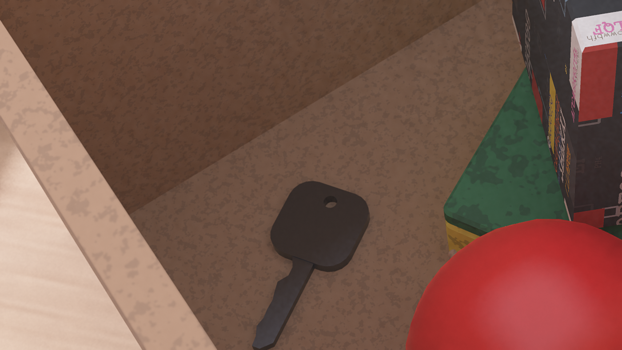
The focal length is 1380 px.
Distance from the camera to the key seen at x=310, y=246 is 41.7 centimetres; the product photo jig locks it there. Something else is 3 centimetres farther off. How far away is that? 44.7 centimetres
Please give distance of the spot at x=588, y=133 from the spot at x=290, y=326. 11.7 centimetres
